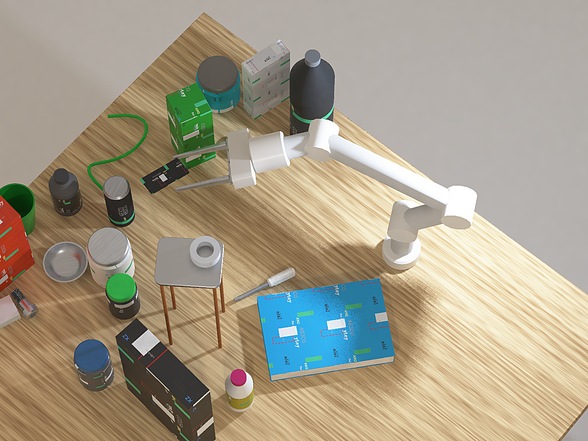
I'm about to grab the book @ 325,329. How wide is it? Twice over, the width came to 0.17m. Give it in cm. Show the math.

True span ≈ 17.0 cm (given)
Answer: 17.0 cm
